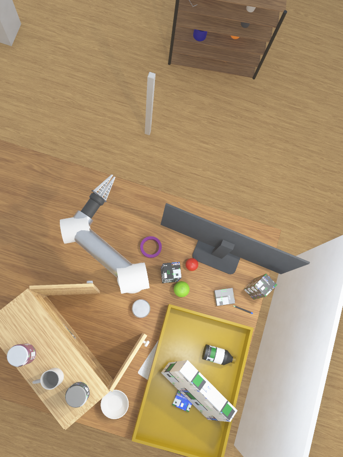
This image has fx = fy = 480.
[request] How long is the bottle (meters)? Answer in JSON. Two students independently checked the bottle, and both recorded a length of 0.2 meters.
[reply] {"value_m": 0.2}
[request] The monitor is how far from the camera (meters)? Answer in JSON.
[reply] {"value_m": 2.69}
